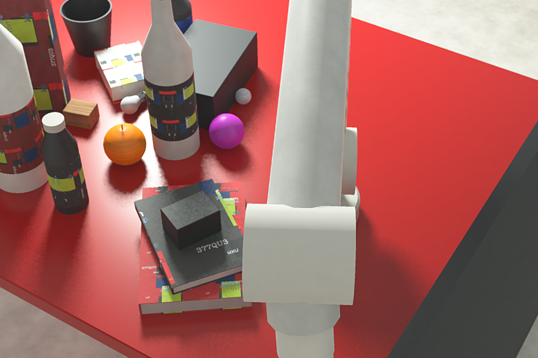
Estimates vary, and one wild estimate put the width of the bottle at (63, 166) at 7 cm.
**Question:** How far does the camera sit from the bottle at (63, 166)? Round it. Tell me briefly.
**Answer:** 130 cm, roughly.

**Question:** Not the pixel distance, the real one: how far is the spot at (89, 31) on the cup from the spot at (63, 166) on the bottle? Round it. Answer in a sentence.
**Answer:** My estimate is 39 cm.

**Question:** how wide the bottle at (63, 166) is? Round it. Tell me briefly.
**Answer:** Somewhere near 5 cm.

